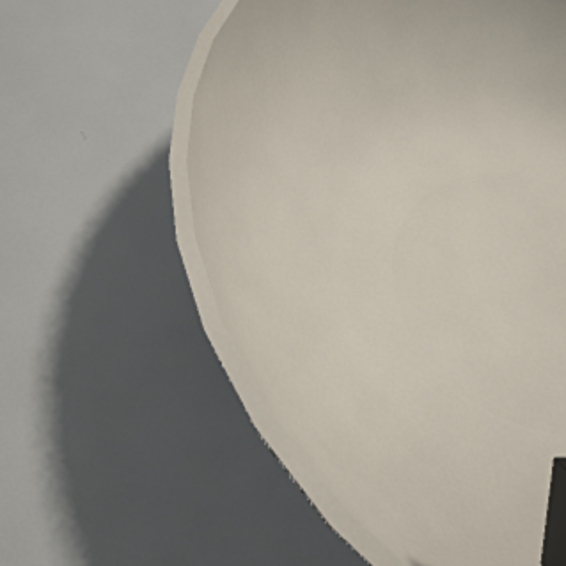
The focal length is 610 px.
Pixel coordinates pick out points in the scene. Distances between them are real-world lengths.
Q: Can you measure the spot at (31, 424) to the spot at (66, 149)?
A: 7.7 cm
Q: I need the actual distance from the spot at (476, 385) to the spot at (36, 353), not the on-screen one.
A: 10.3 cm
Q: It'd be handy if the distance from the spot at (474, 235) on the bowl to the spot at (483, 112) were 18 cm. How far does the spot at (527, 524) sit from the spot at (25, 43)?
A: 18.5 cm
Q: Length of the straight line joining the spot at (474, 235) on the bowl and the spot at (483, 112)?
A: 4.1 cm
